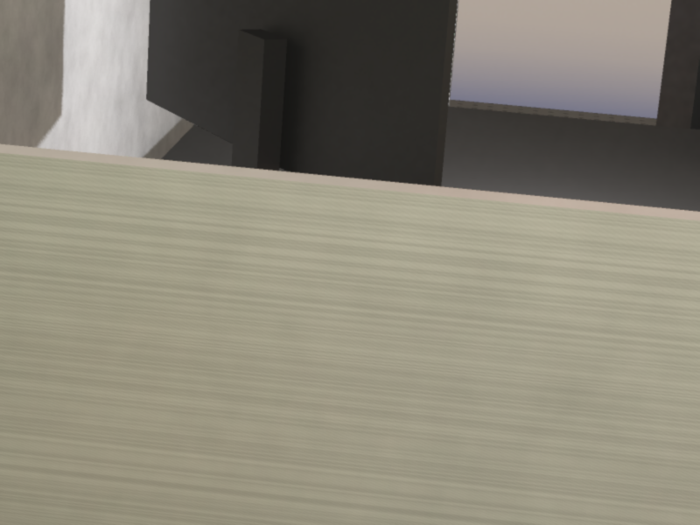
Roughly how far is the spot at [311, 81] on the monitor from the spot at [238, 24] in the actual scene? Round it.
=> approximately 16 centimetres
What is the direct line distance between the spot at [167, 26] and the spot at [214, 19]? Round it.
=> approximately 12 centimetres
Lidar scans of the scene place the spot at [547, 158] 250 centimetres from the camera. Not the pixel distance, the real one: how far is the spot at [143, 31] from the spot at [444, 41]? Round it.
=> approximately 98 centimetres
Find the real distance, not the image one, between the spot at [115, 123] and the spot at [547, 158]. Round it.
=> approximately 63 centimetres
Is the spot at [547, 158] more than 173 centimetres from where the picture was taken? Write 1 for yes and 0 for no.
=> 1
